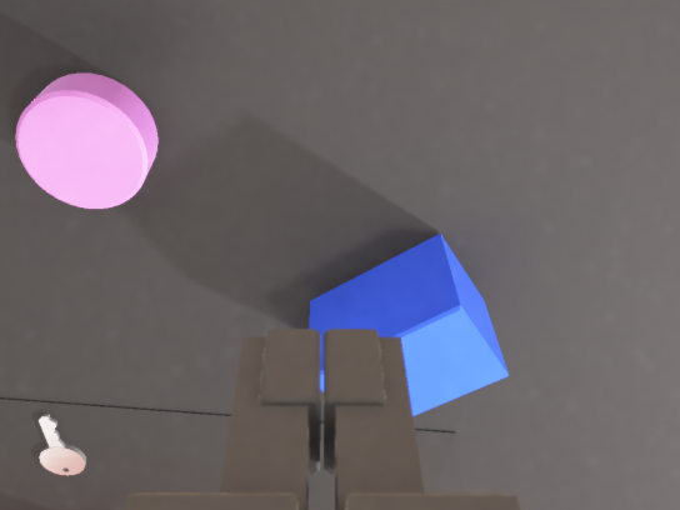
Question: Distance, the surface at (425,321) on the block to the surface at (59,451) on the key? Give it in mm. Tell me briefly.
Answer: Estimated: 238 millimeters.

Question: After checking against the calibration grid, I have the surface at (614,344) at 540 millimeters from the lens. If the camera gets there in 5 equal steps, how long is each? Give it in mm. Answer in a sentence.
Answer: That would be 108 millimeters.

